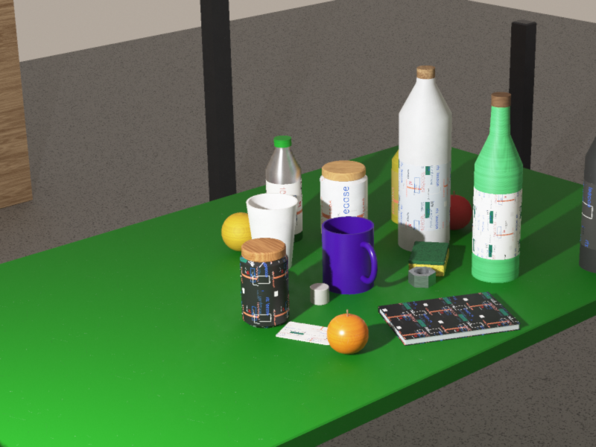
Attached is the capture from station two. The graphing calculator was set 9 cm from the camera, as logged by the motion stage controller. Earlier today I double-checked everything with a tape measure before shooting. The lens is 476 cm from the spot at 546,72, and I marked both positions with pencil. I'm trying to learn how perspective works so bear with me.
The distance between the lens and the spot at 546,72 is 476 cm.
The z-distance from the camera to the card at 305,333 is 149 cm.
